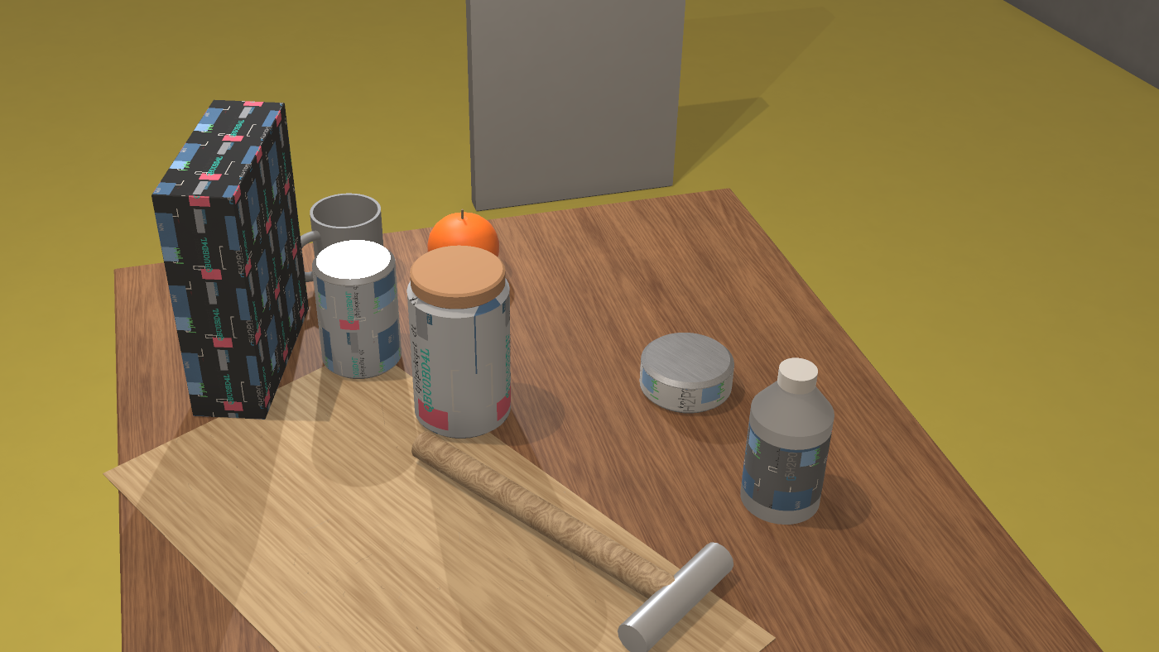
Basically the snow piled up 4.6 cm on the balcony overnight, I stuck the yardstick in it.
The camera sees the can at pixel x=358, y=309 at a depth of 116.1 cm.
